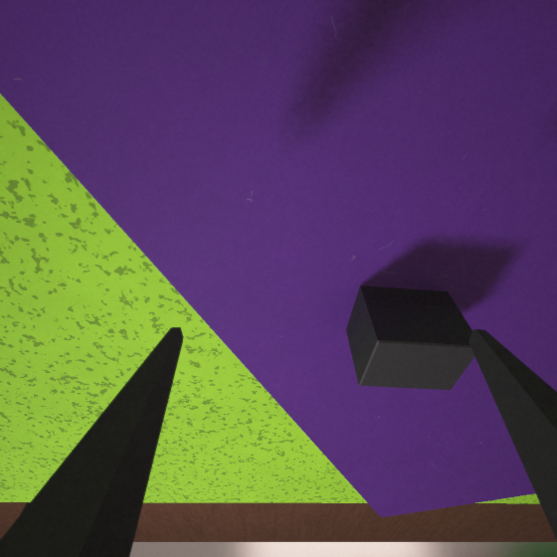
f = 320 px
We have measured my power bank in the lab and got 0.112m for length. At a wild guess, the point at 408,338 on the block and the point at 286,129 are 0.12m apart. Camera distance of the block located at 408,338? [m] 0.162m.
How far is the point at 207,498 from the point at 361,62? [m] 0.475m.
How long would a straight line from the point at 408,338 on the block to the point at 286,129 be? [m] 0.114m.
